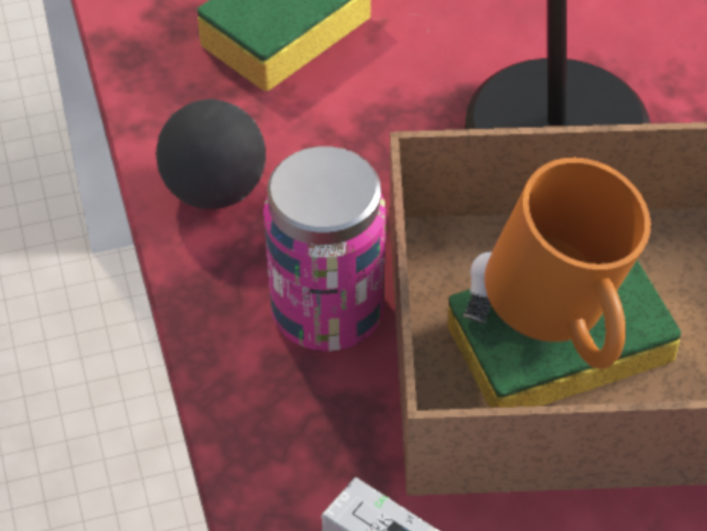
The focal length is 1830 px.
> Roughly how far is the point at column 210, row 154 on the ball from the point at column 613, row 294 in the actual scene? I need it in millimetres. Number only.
269
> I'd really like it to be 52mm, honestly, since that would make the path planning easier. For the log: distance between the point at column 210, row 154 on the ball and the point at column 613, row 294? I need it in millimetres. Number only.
269
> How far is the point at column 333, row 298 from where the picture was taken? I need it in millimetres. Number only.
1013
